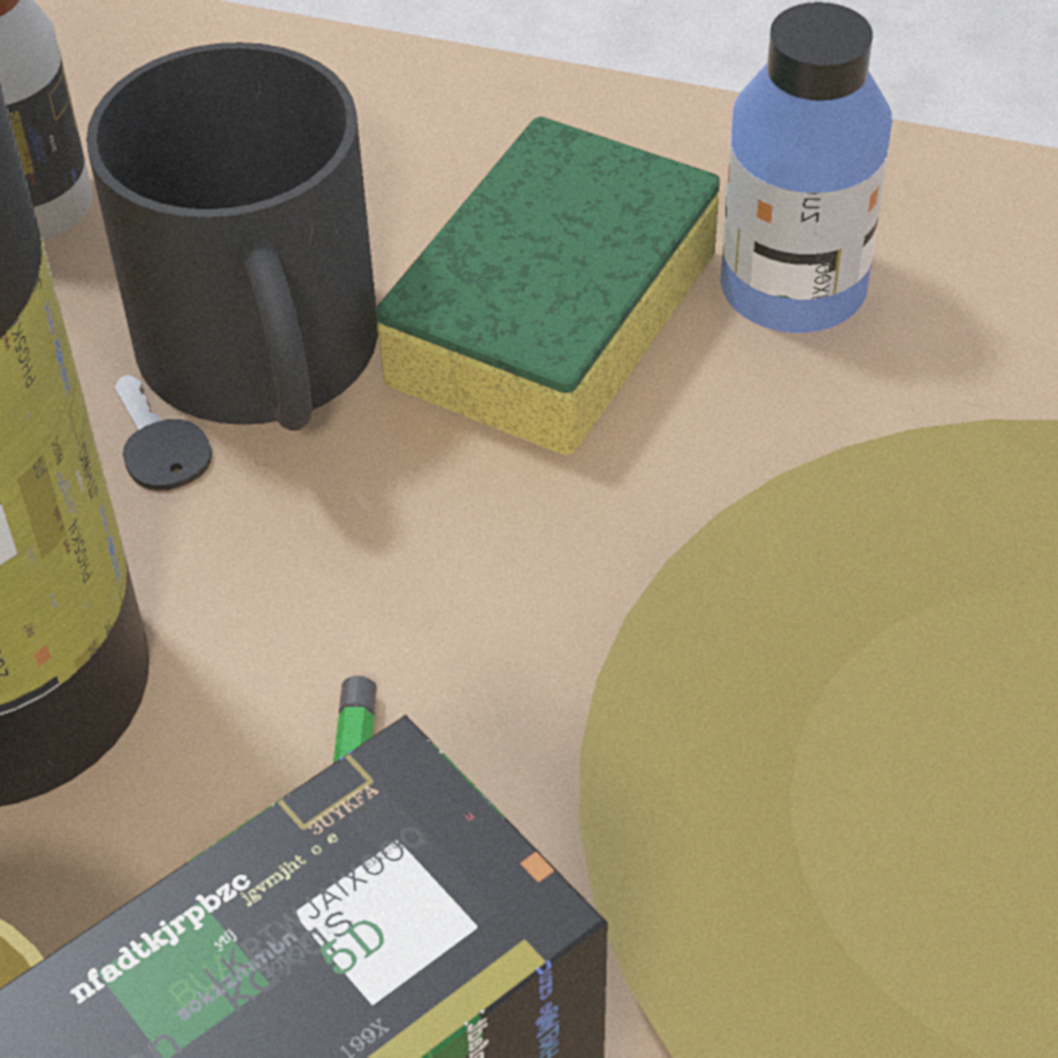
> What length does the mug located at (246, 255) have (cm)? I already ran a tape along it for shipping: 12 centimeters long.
12 centimeters.
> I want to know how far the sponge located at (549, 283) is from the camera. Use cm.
About 65.8 centimeters.
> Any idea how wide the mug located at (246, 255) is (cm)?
About 7.9 centimeters.
